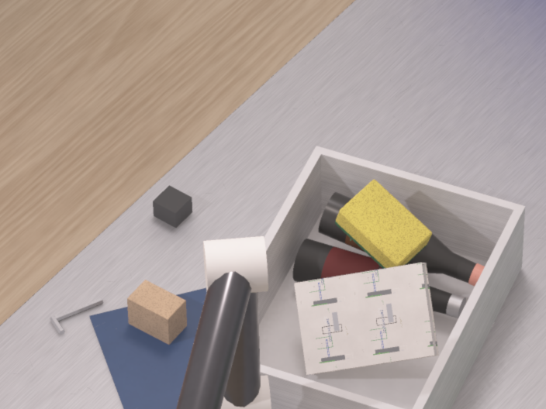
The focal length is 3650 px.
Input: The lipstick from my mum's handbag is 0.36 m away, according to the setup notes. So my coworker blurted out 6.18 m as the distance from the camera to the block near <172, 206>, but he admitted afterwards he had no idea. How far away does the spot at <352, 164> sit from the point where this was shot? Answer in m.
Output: 4.92
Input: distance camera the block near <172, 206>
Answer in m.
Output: 4.99
